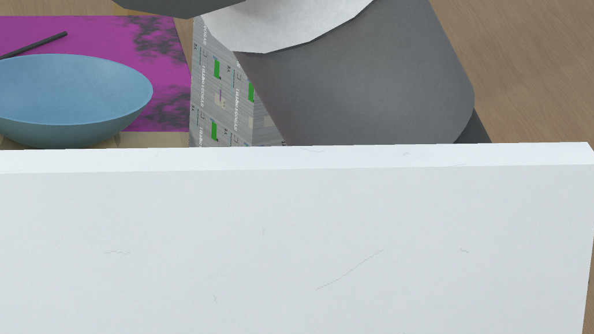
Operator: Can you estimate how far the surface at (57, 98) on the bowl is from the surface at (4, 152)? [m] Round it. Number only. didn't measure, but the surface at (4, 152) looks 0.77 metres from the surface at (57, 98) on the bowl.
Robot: 1.02
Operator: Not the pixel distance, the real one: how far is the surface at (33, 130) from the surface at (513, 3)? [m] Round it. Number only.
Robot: 2.4
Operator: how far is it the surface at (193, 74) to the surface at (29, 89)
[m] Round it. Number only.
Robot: 0.16
